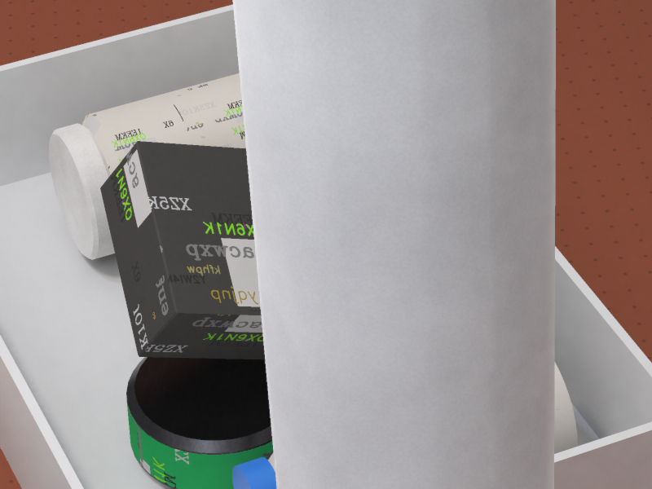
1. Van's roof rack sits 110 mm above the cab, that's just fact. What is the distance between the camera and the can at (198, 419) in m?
1.216 m
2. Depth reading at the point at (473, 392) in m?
0.704 m
